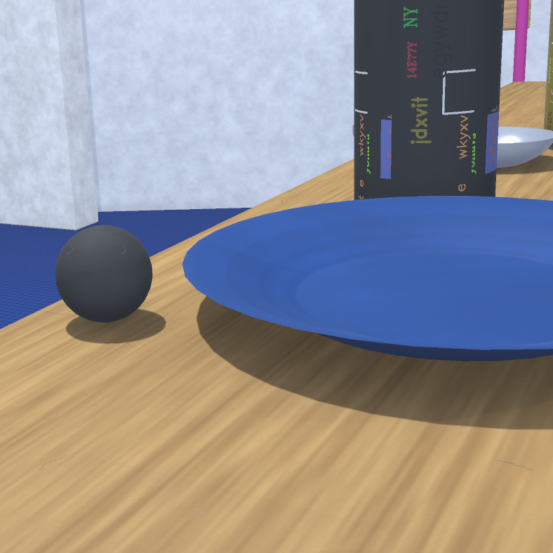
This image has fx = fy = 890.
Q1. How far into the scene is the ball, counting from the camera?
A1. 346mm

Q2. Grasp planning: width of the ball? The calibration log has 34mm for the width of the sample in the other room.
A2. 38mm

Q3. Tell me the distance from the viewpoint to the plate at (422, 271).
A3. 397mm

